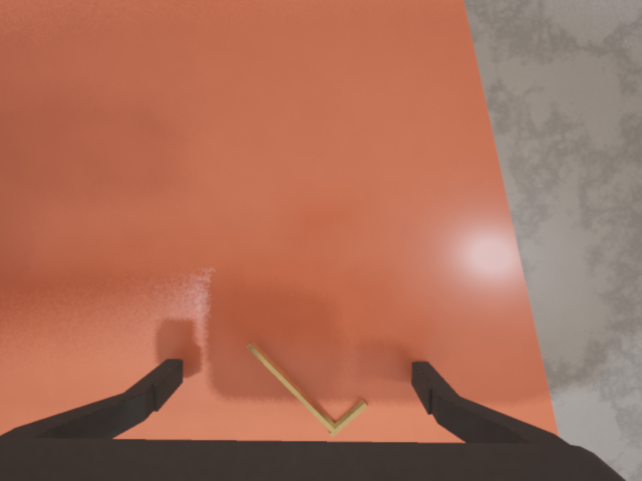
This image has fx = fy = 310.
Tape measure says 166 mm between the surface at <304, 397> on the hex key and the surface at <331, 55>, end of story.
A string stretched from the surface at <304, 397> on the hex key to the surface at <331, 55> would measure 166 mm.
